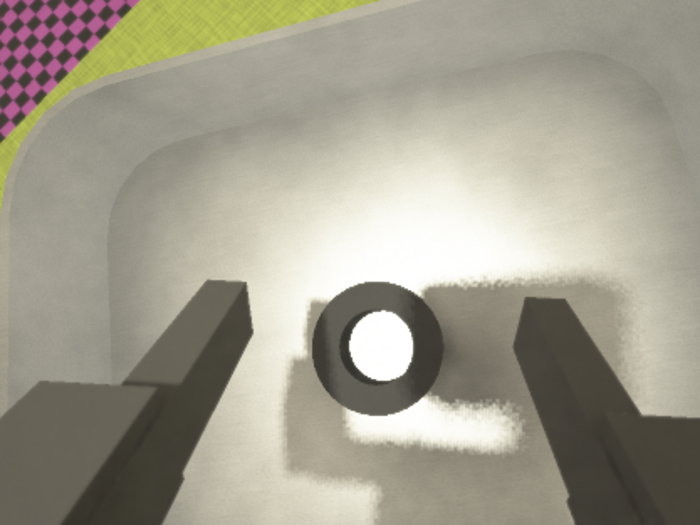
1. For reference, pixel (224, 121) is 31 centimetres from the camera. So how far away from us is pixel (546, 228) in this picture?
24.9 centimetres.
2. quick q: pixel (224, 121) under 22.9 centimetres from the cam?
No
